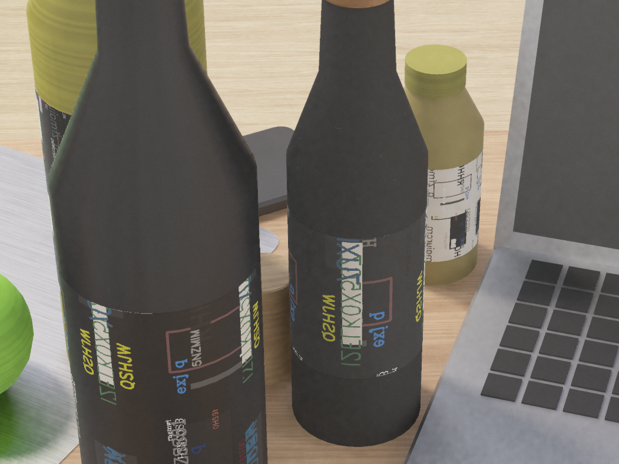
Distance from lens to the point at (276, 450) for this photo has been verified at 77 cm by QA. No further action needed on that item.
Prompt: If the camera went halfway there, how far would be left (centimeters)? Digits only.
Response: 38.5

